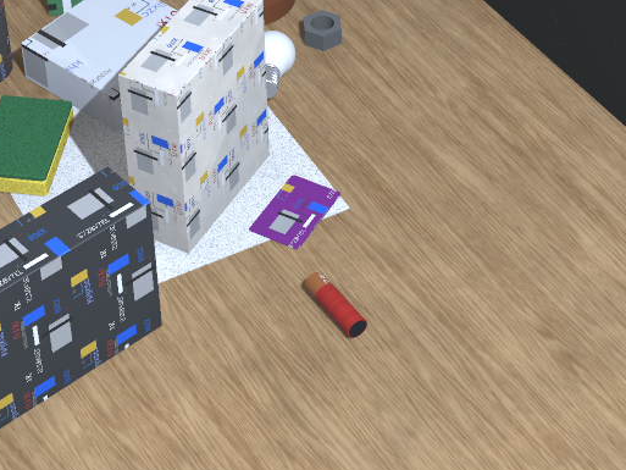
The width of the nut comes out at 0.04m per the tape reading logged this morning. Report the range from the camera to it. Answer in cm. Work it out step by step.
Actual size = 4.0 cm (your figure)
Endpoints: (304, 30), (341, 30)
Size in pixels = 341 - 304 = 37 px
Focal length: about 1970 px
Distance = focal length * actual size / size in pixels = 1970 * 4.0 / 37 = 213.0 cm
